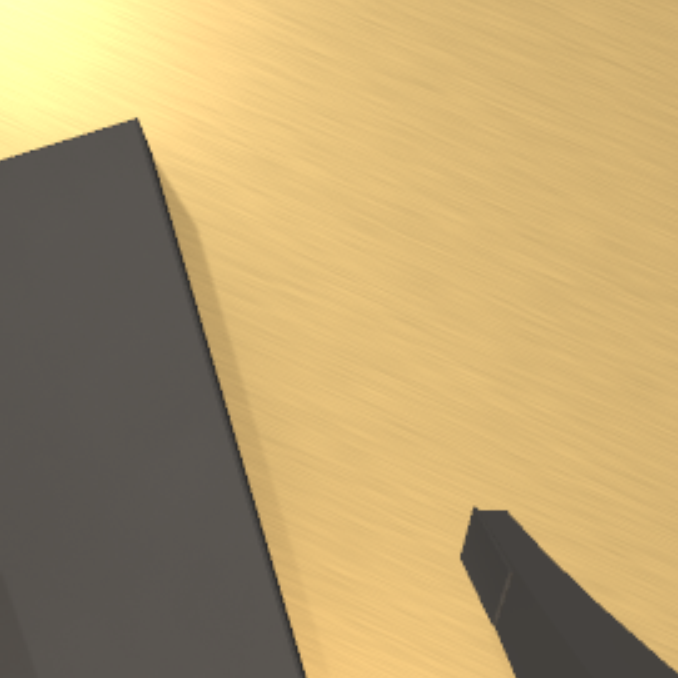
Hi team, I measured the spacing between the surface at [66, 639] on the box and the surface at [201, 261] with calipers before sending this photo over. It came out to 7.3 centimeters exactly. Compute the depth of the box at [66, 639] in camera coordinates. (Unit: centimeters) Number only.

8.7

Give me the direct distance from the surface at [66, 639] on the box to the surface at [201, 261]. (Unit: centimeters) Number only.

7.3

